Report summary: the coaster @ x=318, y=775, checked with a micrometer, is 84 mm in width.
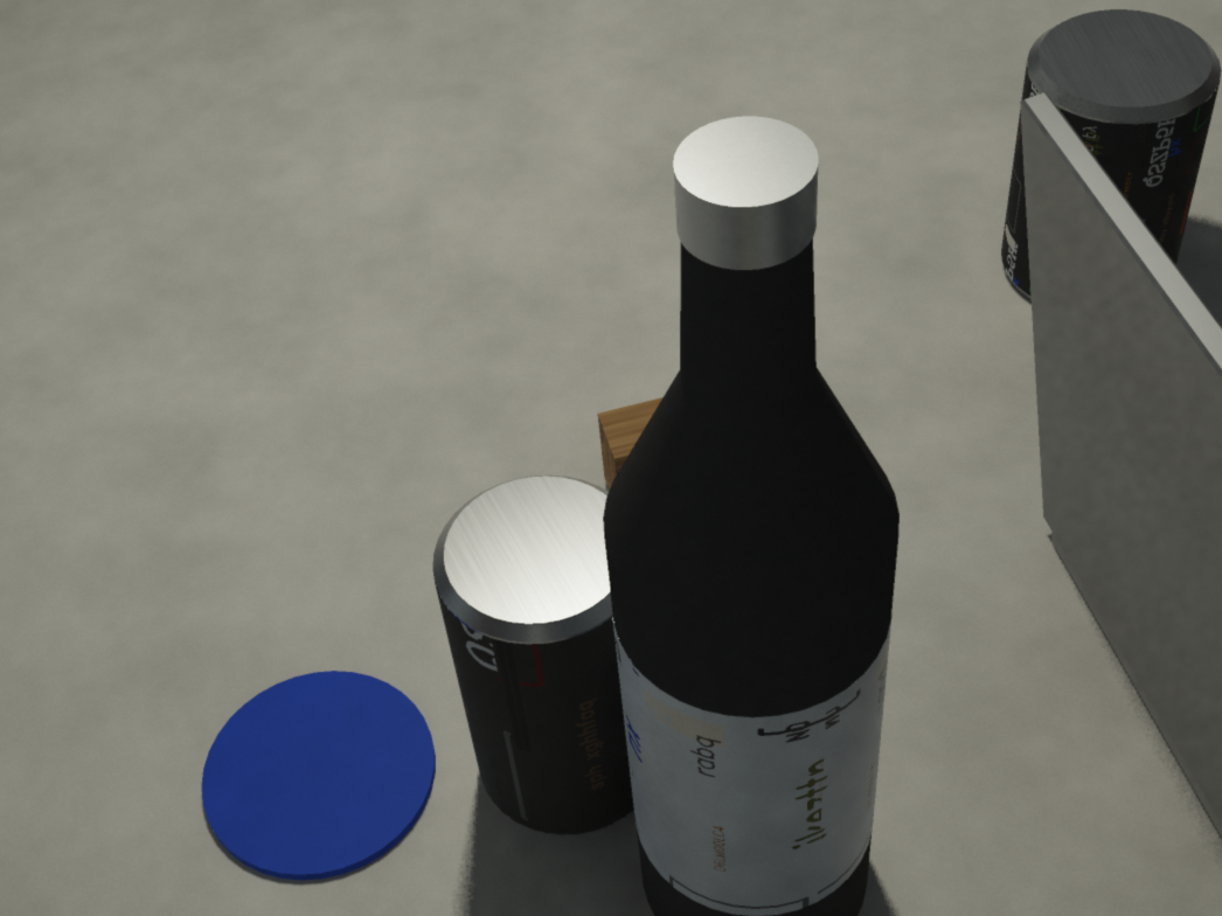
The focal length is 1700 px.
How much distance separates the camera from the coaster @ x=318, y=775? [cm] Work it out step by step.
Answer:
True span = 8.4 cm (given)
Edge pixels: (209, 819), (429, 731)
Span in pixels = sqrt((429 - 209)^2 + (819 - 731)^2) = 237 px
Depth = focal length * true span / span in pixels = 1700 * 8.4 / 237 = 60.3 cm
